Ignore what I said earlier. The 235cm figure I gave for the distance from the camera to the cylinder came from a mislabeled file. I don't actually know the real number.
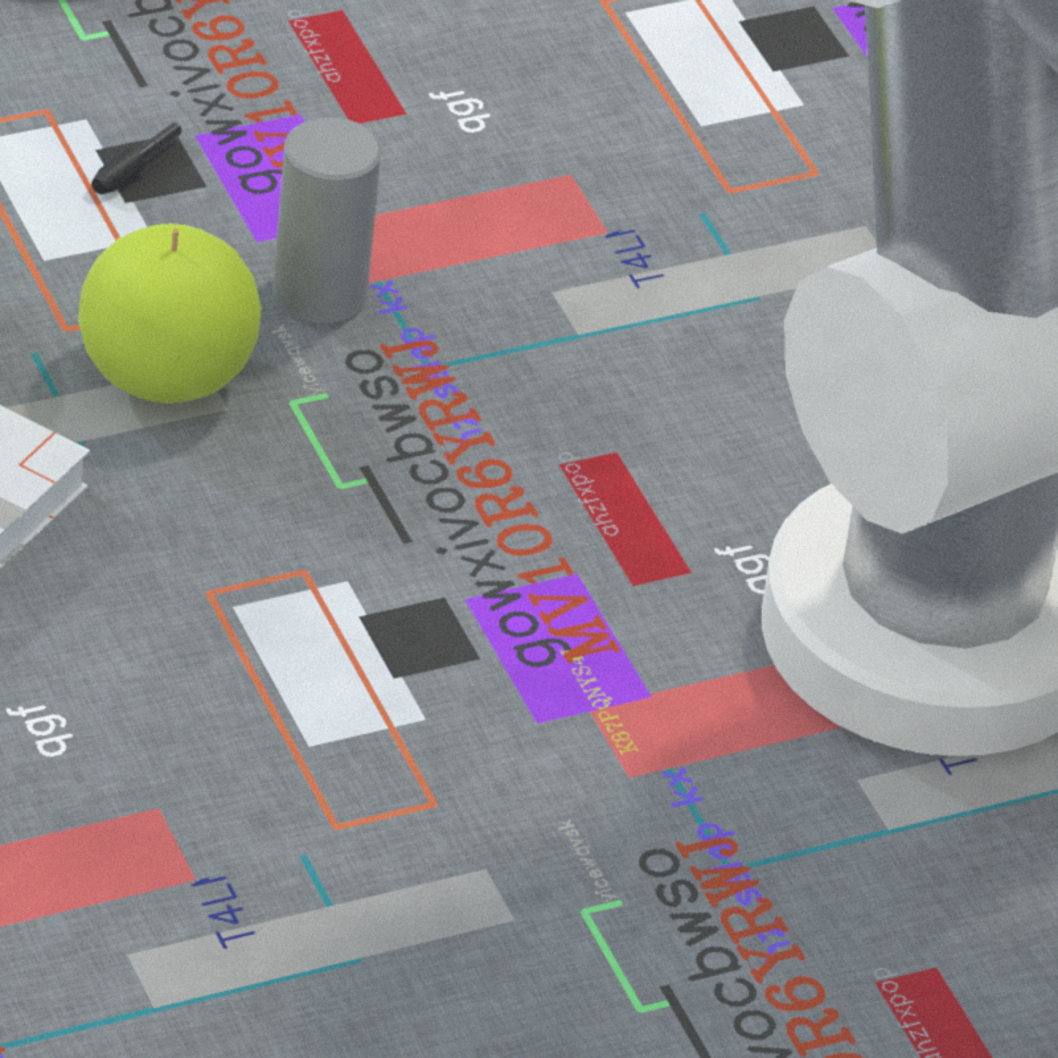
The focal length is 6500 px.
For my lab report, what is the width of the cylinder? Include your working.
Depth ≈ 272.2 cm
Edge pixels: (279, 216), (373, 224)
Apparent size = √((373 − 279)² + (224 − 216)²) = 94 px
Physical size = depth × apparent size / focal length = 272.2 × 94 / 6500 = 3.9 cm
